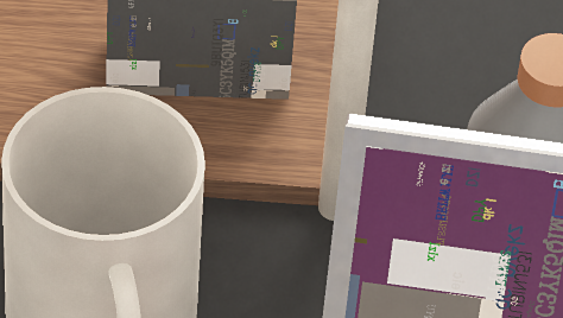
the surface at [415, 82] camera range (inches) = 56
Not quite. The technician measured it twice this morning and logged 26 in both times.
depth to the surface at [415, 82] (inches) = 26
